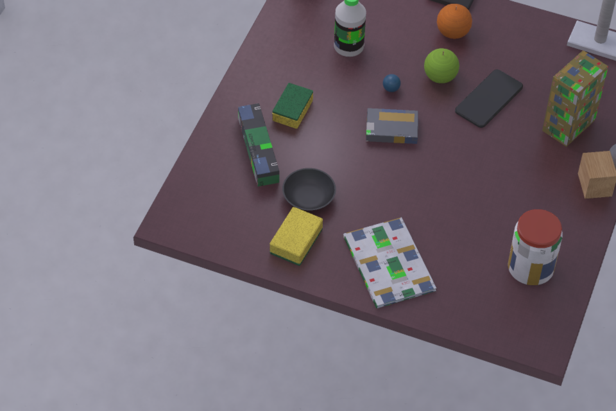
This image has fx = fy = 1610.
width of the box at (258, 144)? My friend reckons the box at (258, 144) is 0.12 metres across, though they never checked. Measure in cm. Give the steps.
Distance from the camera ≈ 321.0 cm
Edge pixels: (246, 148), (270, 141)
Size in pixels = √((270 - 246)² + (148 - 141)²) = 25 px
Actual size = distance from the camera · size in pixels / focal length = 321.0 · 25 / 1610 = 5.0 cm
